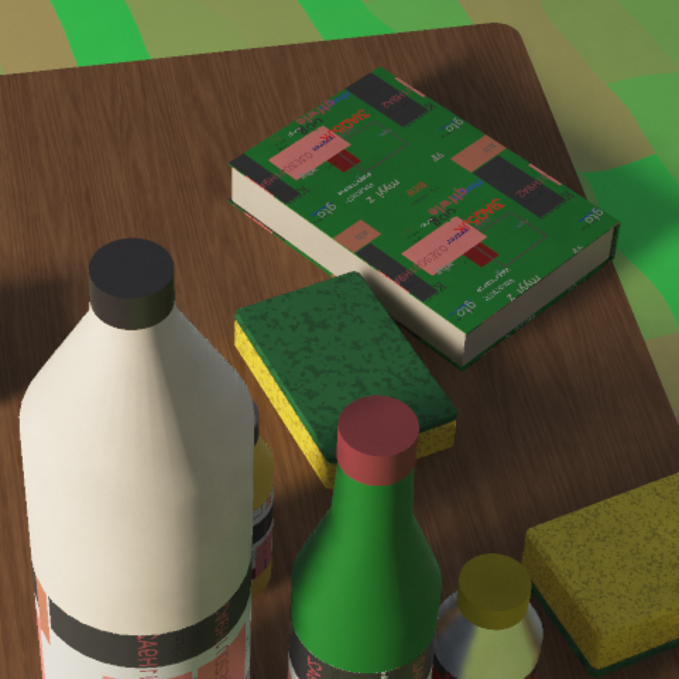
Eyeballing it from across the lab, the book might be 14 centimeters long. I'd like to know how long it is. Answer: 17.9 centimeters
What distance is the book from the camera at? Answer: 121.2 centimeters
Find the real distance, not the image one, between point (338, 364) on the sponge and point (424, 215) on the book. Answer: 11.8 centimeters
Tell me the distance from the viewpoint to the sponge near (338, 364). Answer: 114.1 centimeters
